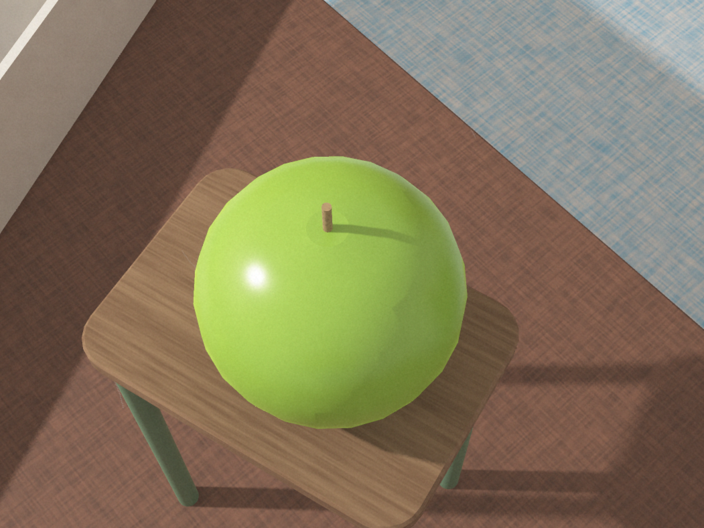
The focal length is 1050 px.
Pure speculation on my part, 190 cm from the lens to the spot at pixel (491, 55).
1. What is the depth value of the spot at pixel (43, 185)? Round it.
Approximately 55 cm.
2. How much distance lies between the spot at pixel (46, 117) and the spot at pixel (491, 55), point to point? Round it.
Approximately 119 cm.
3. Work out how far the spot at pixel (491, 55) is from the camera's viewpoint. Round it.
Approximately 164 cm.
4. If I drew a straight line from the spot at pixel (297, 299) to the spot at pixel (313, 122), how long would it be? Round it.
Approximately 32 cm.
